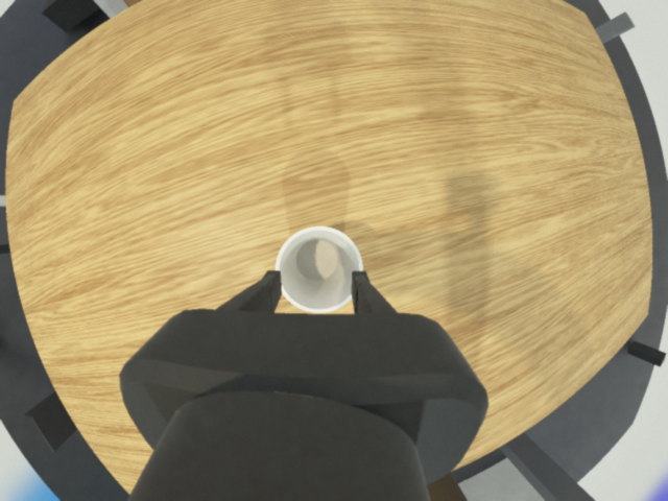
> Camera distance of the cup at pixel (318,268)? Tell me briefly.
Roughly 12 in.
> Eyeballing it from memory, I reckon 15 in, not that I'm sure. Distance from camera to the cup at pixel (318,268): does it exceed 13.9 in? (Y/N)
N
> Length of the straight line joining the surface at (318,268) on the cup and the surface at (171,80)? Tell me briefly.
Estimated: 13 in.
